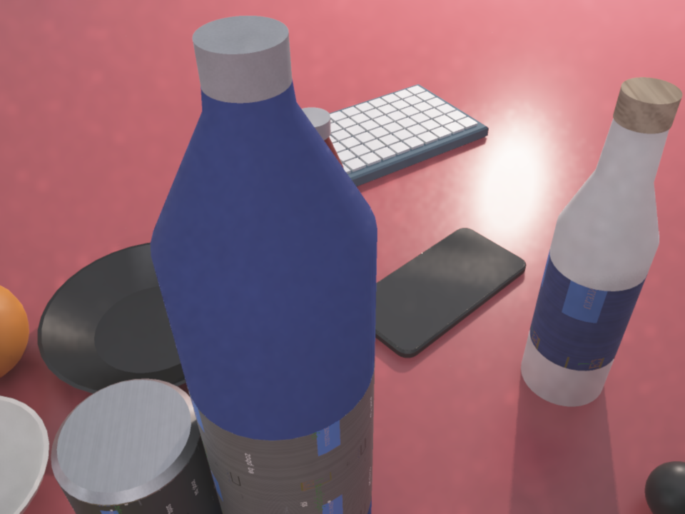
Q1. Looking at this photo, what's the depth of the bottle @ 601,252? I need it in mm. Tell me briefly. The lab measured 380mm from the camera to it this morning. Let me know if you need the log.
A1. Depth: 380mm.

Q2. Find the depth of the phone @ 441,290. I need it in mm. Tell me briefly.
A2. 551mm.

